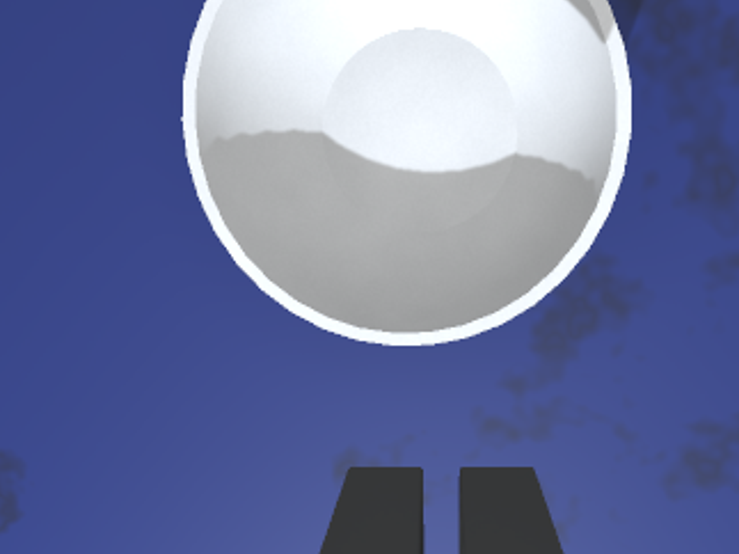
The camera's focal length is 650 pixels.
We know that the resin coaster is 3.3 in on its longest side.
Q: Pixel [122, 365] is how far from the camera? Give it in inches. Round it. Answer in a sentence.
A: Its depth is about 8 in.
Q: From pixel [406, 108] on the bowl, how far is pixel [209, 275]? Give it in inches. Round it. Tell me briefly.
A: Straight line: 3 in.
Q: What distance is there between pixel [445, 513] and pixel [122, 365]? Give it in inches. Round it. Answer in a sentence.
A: The distance is about 4 in.
